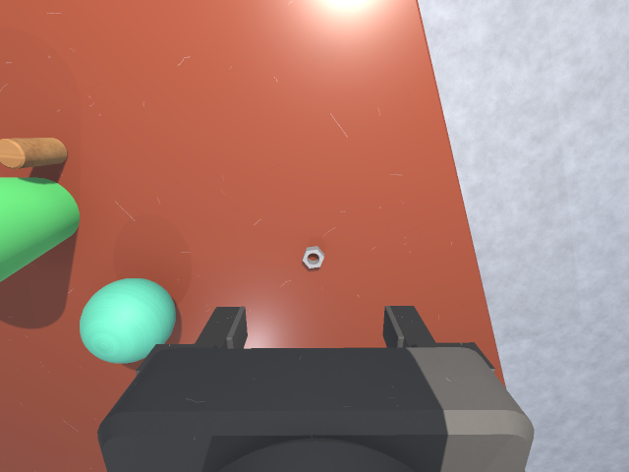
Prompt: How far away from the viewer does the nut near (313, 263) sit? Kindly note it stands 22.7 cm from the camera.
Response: 22.7 cm.

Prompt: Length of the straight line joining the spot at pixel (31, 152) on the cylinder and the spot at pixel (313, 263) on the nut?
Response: 18.7 cm.

